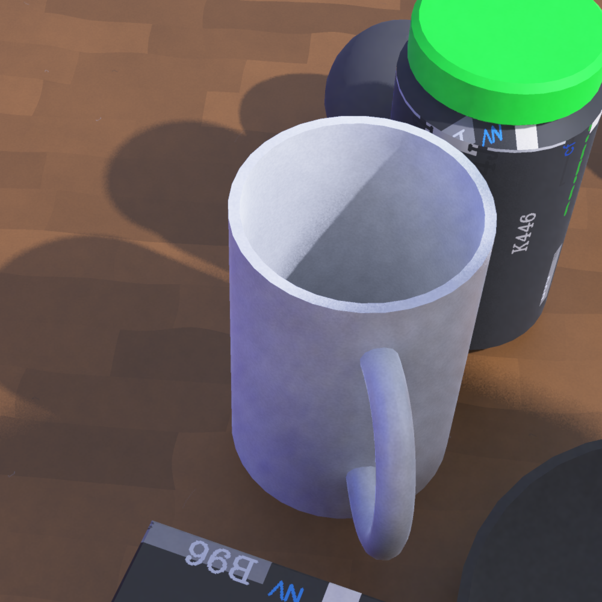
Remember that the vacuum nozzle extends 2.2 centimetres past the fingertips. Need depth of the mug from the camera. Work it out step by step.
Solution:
True size ≈ 6.7 cm
Edge pixels: (230, 304), (466, 358)
Size in pixels = √((466 - 230)² + (358 - 304)²) = 242 px
Focal length ≈ 1250 px
Distance from the camera = focal length · true size / size in pixels = 1250 · 6.7 / 242 = 34.6 cm
